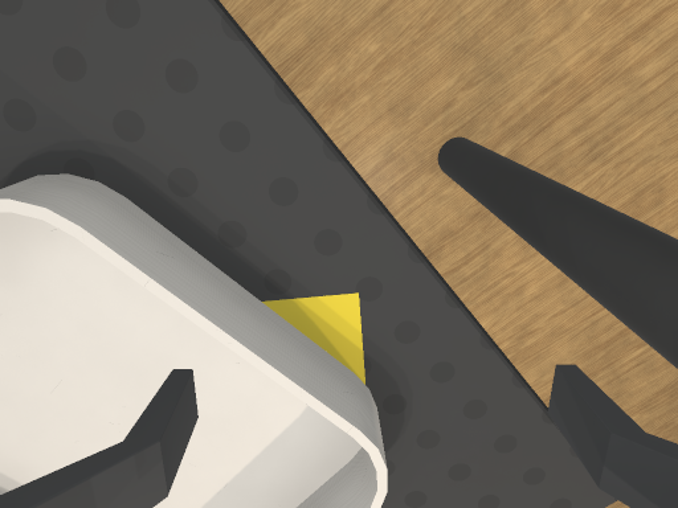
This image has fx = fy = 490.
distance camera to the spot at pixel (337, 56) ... 102 centimeters.
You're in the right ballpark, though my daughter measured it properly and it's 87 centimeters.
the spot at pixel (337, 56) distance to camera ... 87 centimeters.
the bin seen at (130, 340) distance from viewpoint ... 24 centimeters.
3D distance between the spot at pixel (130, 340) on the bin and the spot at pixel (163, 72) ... 13 centimeters.
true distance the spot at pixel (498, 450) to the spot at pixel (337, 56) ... 76 centimeters.
